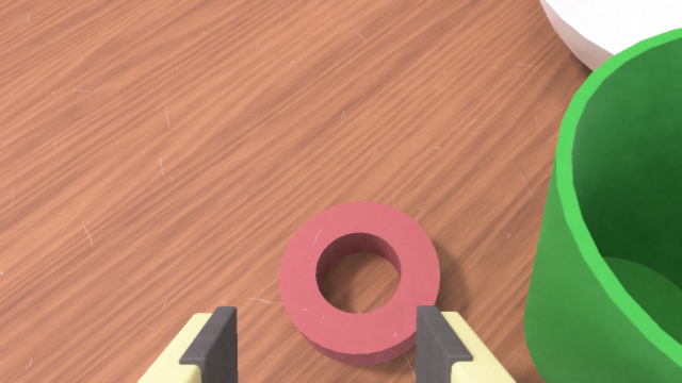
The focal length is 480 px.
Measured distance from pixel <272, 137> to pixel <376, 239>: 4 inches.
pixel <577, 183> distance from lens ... 6 inches
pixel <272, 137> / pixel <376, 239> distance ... 4 inches
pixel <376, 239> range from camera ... 9 inches
